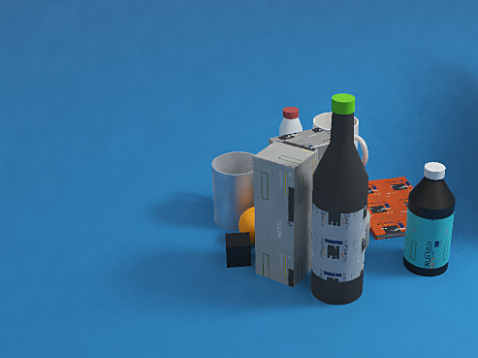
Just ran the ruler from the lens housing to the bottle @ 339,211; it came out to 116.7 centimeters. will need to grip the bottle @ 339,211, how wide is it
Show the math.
Distance ≈ 116.7 cm (given)
Edges: (312, 198), (366, 199)
Size in the image = √((366 - 312)² + (199 - 198)²) = 54 px
Focal length ≈ 690 px
Physical size = distance · size in the image / focal length = 116.7 · 54 / 690 = 9.1 cm
